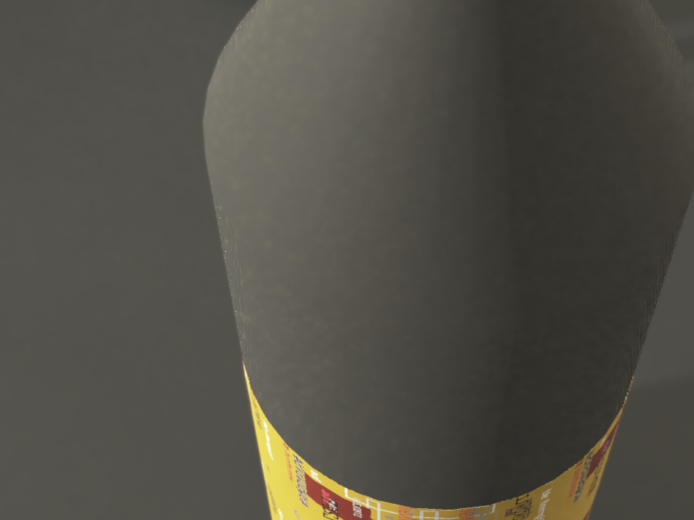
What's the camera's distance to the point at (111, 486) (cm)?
It's roughly 47.3 centimetres from the lens.

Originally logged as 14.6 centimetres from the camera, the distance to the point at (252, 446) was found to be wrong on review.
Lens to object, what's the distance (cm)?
I'd say 47.9 centimetres.

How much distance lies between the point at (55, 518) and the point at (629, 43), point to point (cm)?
approx 30 centimetres

